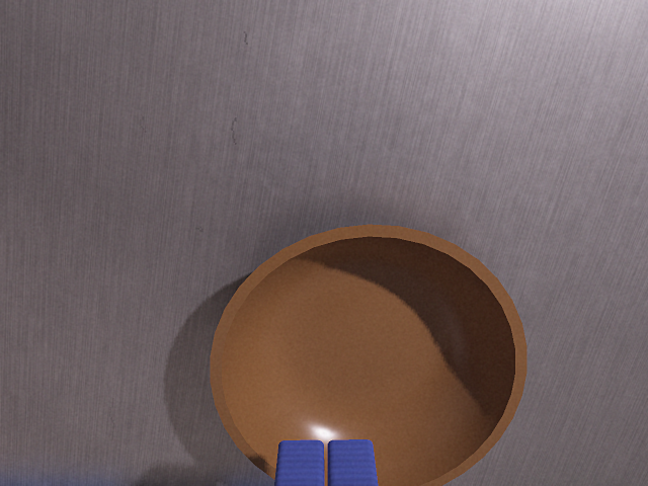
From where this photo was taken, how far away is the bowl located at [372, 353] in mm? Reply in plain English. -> It's roughly 157 millimeters from the lens.
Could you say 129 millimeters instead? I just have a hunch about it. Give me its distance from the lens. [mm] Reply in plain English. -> The depth is 157 millimeters.
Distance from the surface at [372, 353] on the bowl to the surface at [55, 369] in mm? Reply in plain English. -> Roughly 96 millimeters in a straight line.
